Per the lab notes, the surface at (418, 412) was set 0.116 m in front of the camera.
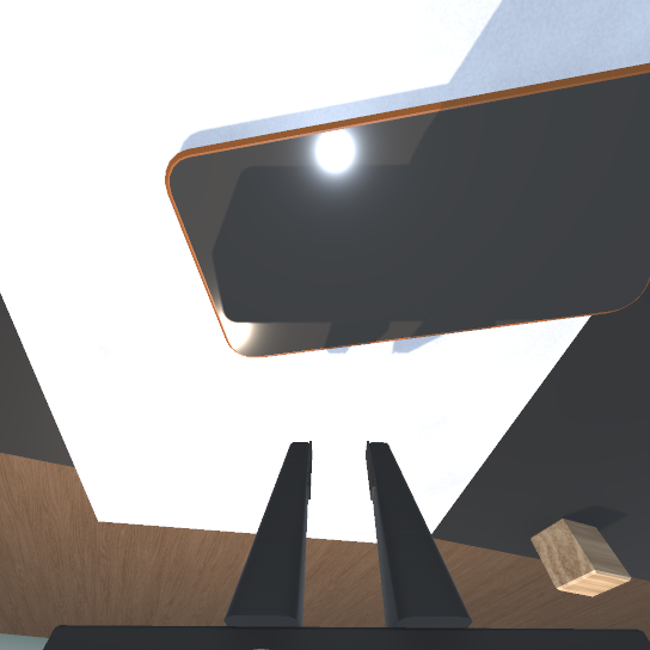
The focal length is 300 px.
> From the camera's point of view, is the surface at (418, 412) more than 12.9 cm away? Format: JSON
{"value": false}
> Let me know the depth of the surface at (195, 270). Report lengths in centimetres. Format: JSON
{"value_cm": 8.5}
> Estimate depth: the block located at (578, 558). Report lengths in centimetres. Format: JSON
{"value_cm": 14.7}
